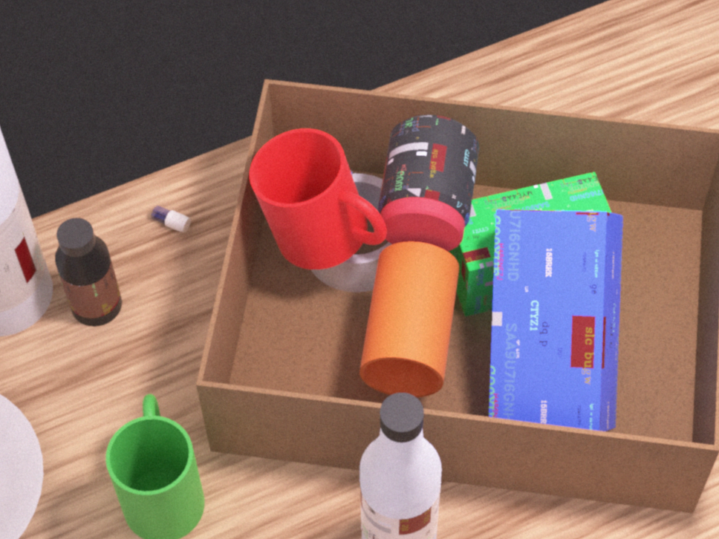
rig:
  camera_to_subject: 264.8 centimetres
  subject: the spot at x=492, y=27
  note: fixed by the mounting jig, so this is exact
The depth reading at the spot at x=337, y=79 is 259.5 centimetres.
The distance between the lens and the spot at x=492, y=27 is 264.8 centimetres.
